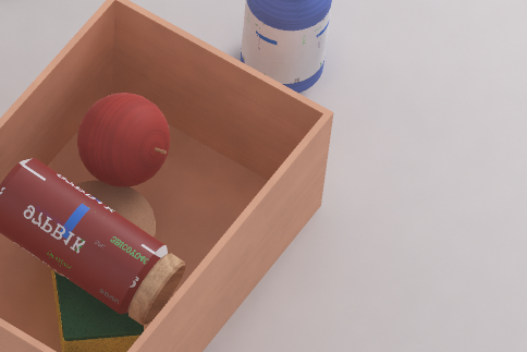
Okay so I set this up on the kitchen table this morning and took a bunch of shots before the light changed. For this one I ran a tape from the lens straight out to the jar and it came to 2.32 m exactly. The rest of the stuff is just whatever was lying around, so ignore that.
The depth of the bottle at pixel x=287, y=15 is 2.45 m.
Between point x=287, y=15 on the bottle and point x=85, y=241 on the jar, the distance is 0.27 m.
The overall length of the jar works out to 0.15 m.
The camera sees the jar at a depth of 2.32 m.
